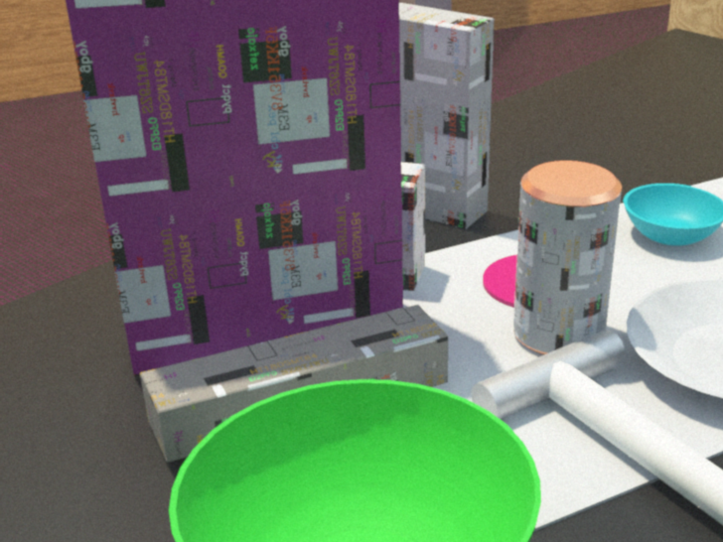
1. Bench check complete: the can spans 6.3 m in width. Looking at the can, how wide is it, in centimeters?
About 6.3 centimeters, going by the photo. Is 6.3 m a typo?
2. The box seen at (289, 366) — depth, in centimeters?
63.7 centimeters
